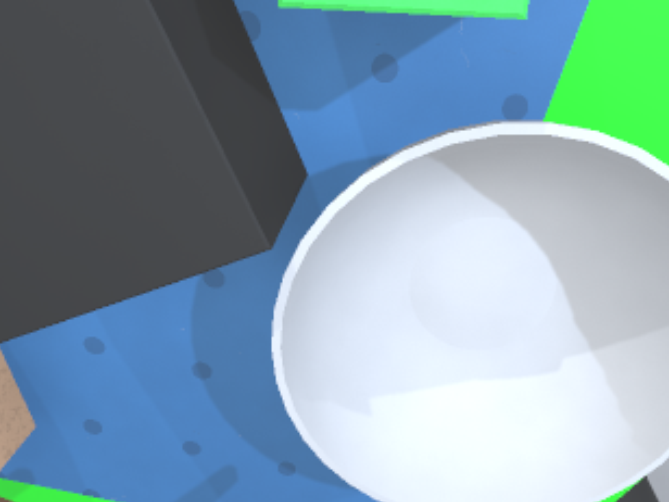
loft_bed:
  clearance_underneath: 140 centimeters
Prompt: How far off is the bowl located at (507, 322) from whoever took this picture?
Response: 25.3 centimeters.

